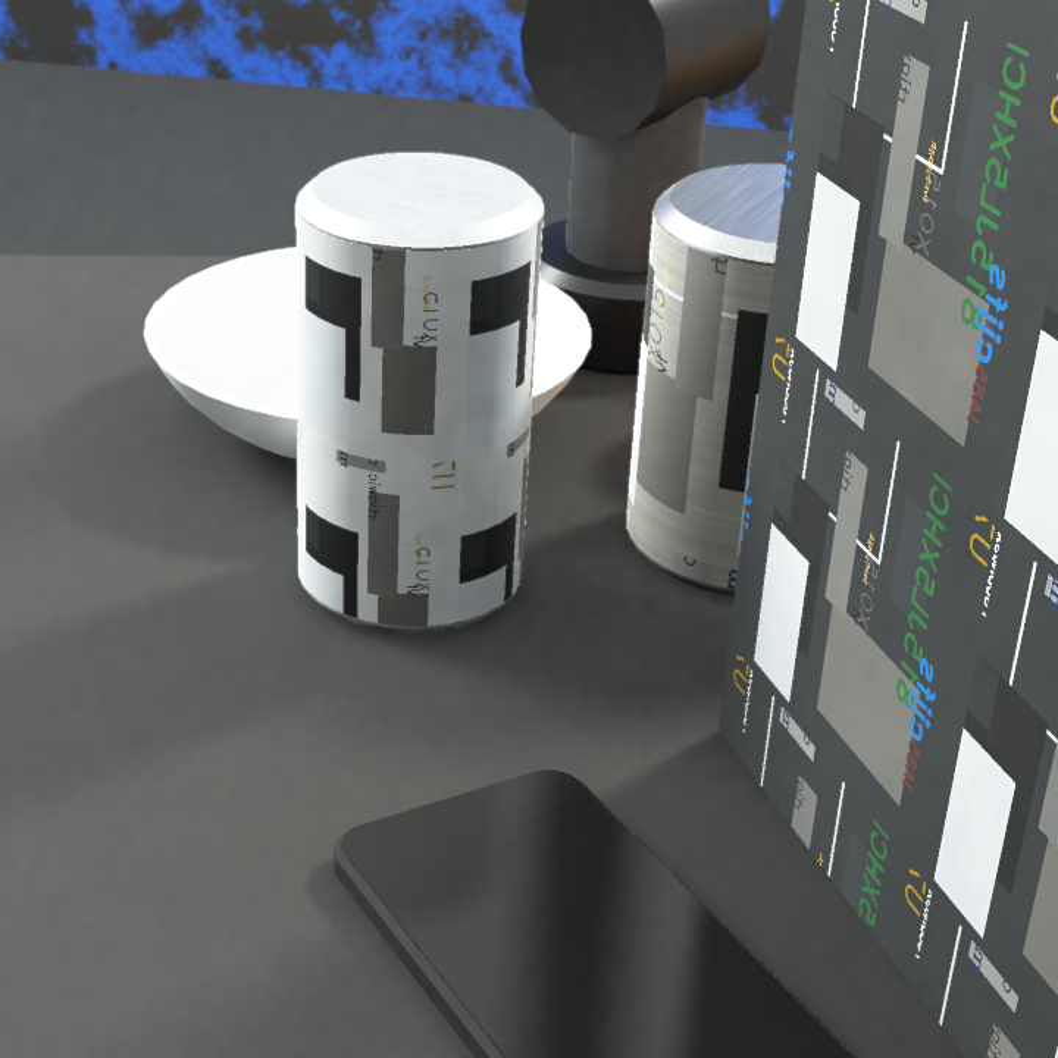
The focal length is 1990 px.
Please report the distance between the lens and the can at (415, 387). 52.3 cm
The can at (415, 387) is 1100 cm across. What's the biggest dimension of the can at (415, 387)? 13.3 cm
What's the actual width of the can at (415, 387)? 1100 cm can't be right. It looks like about 6.4 cm.
